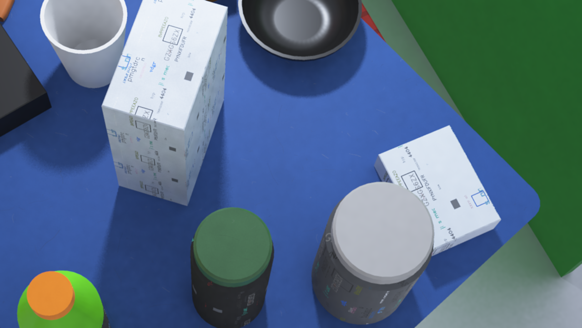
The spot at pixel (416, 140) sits 93 centimeters from the camera.
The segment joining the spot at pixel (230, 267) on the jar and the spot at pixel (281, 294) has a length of 16 centimeters.
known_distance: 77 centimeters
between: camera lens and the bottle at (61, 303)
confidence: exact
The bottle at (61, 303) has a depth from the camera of 77 centimeters.
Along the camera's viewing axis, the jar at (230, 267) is 81 centimeters out.
